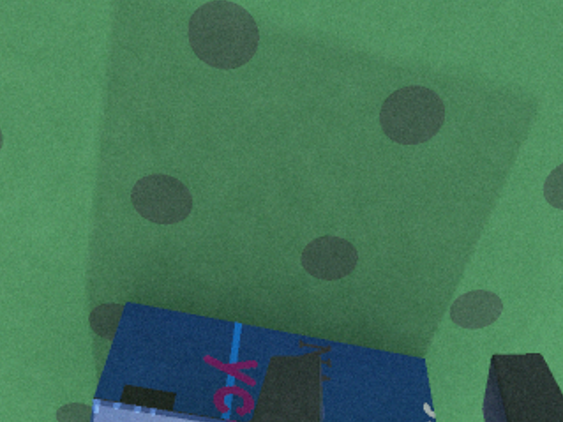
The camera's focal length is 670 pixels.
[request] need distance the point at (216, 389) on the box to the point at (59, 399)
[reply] 2.5 inches
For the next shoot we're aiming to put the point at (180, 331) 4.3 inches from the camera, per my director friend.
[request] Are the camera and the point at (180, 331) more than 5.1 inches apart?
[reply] yep
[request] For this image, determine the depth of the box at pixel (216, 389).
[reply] 6.1 inches
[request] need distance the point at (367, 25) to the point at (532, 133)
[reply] 1.7 inches
